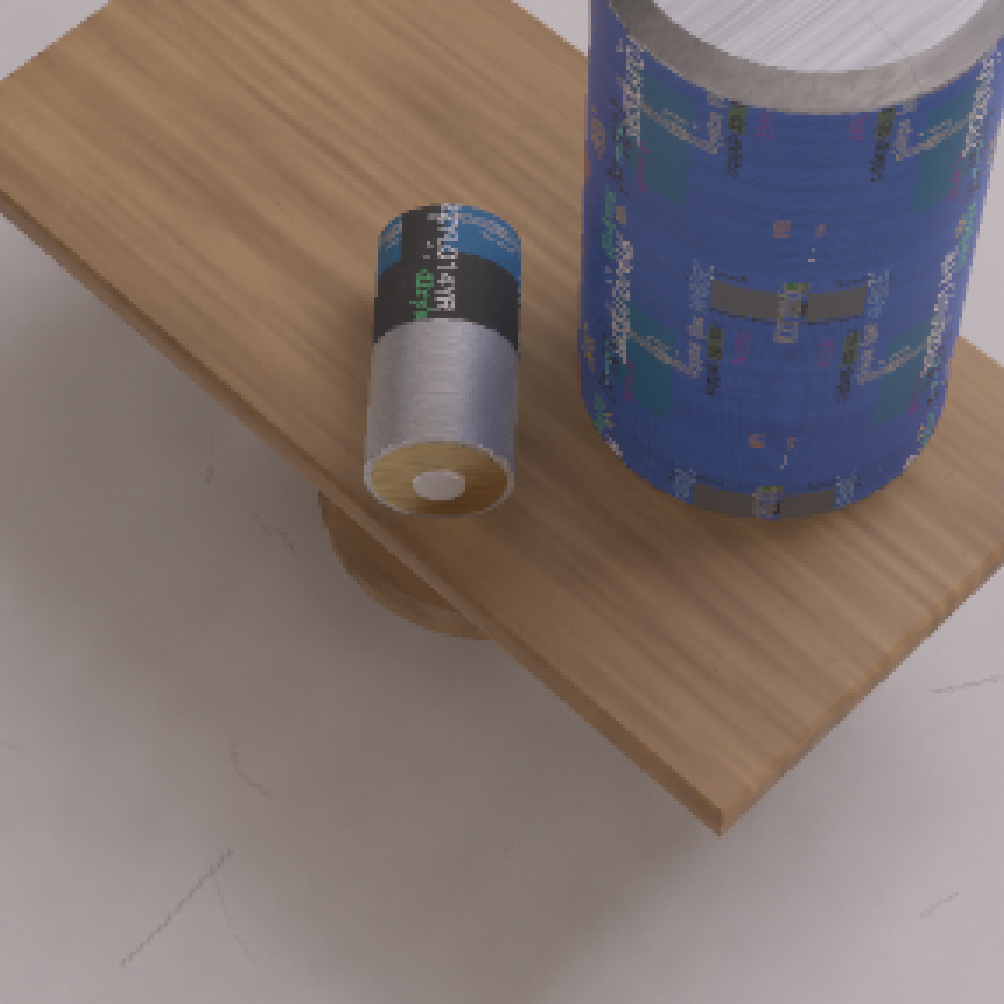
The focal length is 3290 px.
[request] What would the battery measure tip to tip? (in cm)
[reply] About 5.5 centimeters
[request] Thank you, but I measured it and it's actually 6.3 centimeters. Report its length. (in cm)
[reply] 6.3 centimeters
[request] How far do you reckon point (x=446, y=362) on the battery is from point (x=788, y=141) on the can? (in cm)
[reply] About 11.5 centimeters
